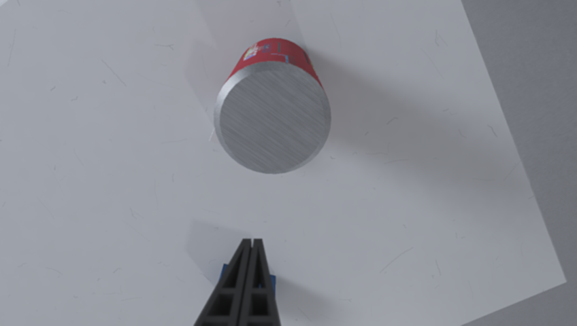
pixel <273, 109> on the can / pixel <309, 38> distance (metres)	0.127
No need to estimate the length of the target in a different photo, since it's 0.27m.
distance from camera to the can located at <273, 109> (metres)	0.205
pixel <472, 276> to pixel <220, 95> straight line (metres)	0.354
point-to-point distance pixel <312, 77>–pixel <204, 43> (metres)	0.142
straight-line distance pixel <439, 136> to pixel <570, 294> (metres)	1.504
